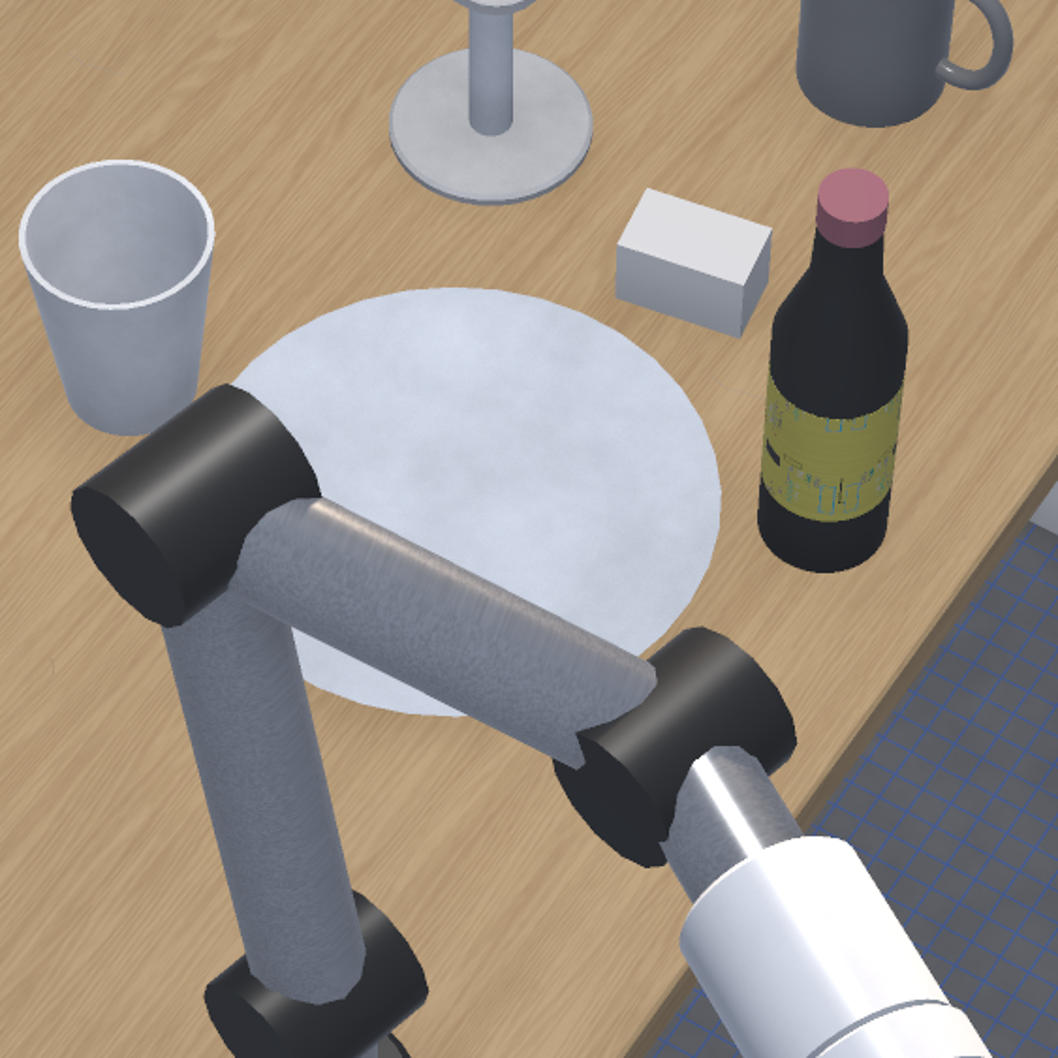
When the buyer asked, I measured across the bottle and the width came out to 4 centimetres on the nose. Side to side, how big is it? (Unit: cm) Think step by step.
Real span ≈ 4.0 cm (as stated)
No estimate is needed, so the answer is 4.0 cm.
